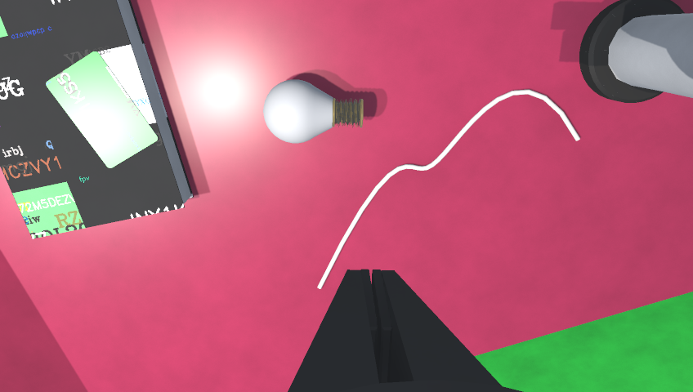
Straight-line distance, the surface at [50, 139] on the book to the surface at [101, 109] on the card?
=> 55 mm
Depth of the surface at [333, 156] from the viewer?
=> 472 mm
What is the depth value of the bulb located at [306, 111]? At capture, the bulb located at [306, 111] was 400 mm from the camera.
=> 400 mm
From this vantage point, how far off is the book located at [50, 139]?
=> 423 mm
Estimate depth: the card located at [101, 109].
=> 415 mm
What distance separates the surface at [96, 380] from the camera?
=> 536 mm
